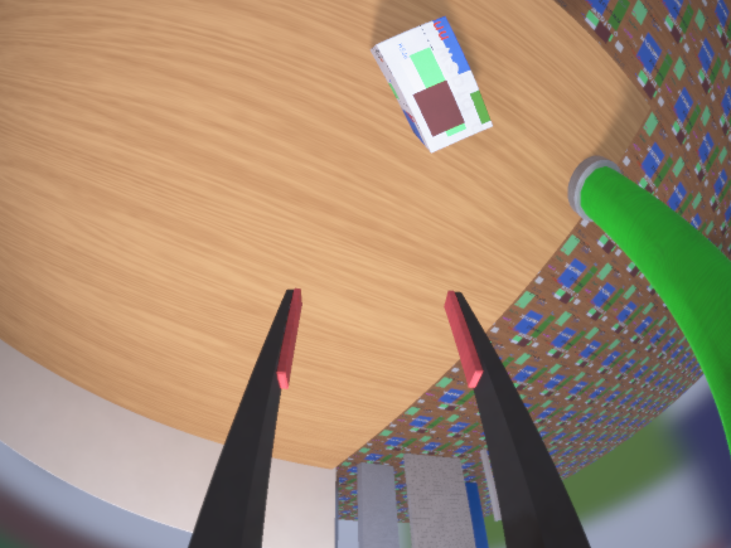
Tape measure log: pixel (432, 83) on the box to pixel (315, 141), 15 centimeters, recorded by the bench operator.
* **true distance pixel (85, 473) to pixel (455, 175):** 98.9 centimeters
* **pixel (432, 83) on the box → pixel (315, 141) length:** 15 centimeters
